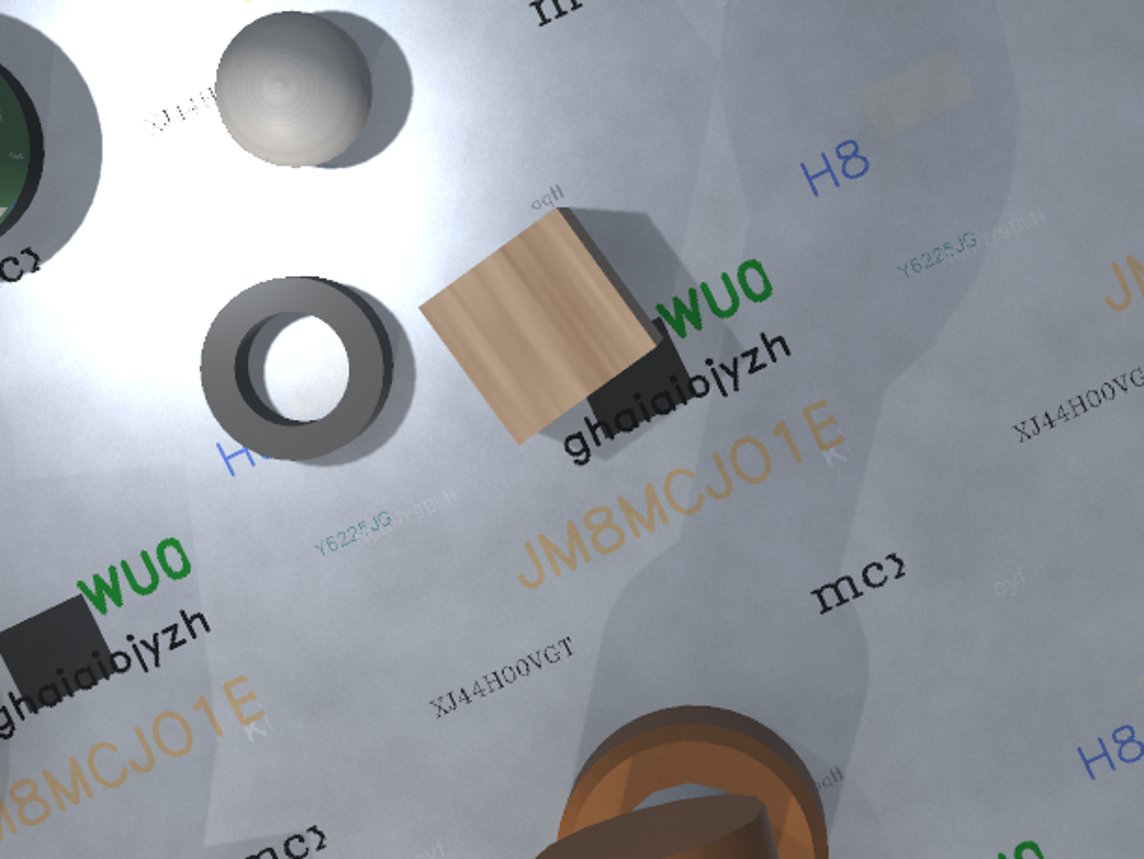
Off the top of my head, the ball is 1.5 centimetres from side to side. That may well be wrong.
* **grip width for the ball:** 4.2 centimetres
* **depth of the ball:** 68.1 centimetres
